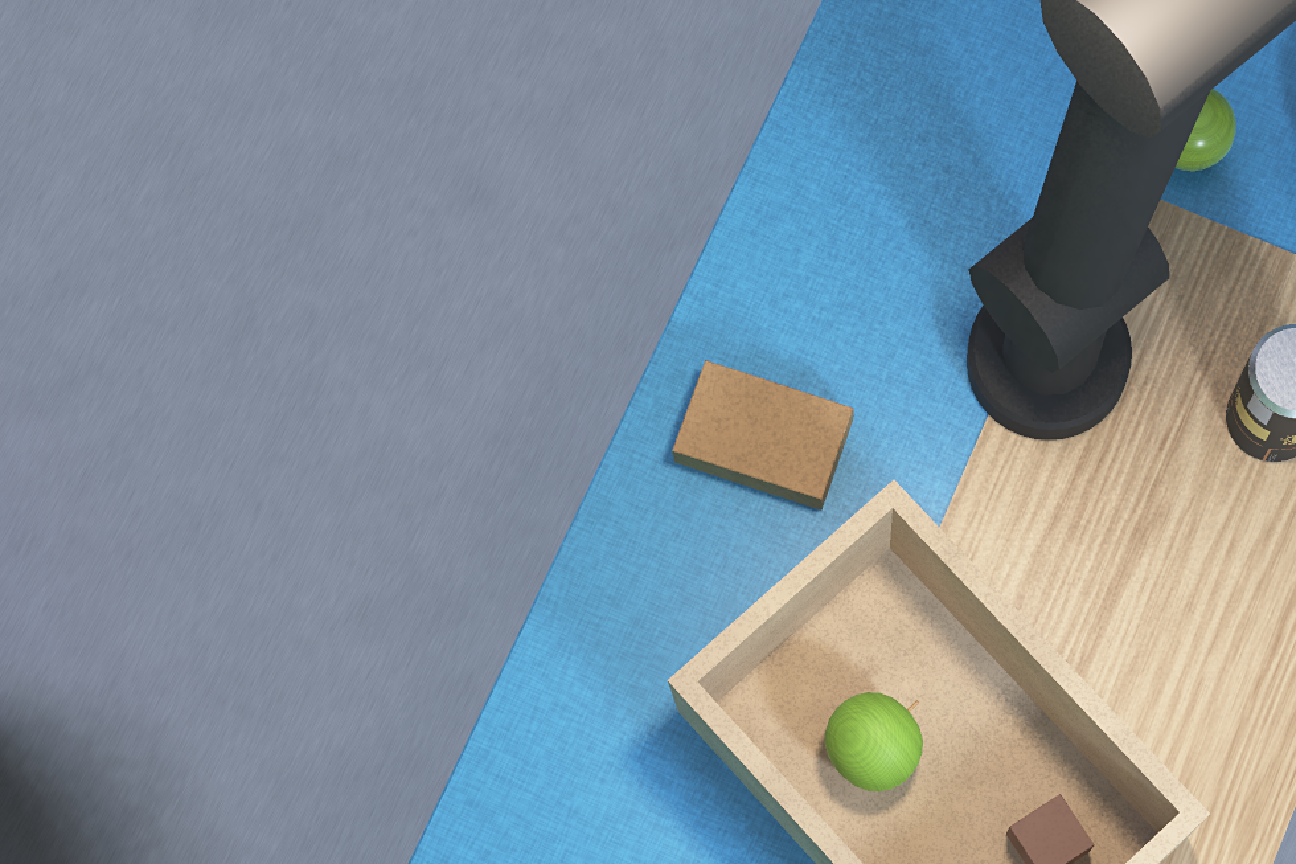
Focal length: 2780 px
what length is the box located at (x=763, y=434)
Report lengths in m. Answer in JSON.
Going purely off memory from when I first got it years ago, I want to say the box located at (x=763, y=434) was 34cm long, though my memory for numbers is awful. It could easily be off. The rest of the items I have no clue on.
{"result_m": 0.11}
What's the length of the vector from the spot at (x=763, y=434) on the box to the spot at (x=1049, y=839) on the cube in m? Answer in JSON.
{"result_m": 0.34}
